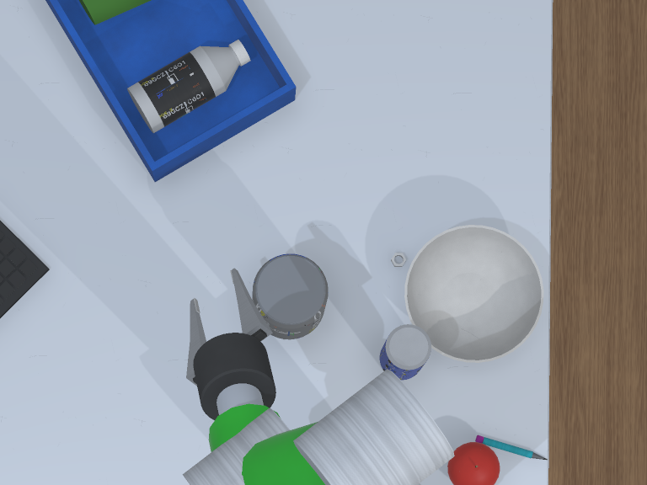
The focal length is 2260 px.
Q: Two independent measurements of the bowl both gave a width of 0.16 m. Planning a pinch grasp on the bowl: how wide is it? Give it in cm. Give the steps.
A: Actual span: about 16.0 cm (given)
Answer: 16.0 cm
